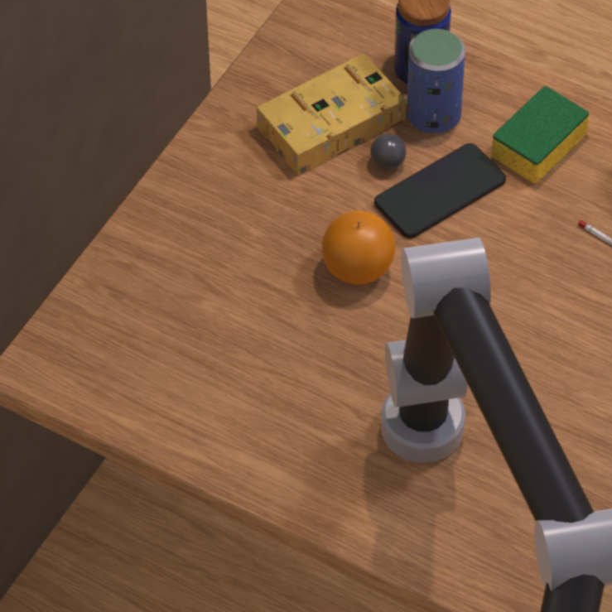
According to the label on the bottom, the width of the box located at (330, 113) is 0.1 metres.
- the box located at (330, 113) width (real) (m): 0.1
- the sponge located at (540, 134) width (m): 0.08
